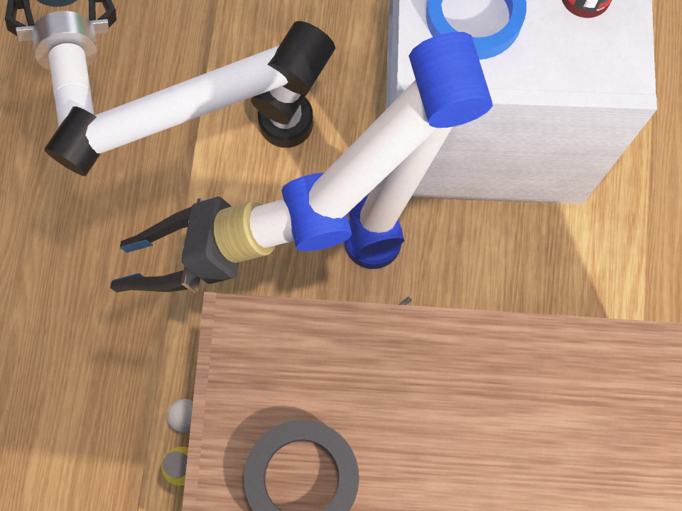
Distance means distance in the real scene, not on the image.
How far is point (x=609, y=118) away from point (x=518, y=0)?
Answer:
161 millimeters
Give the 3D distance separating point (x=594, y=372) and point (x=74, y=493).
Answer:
1283 millimeters
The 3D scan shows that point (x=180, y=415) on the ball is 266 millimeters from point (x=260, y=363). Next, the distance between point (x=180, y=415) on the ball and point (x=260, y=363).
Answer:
266 millimeters
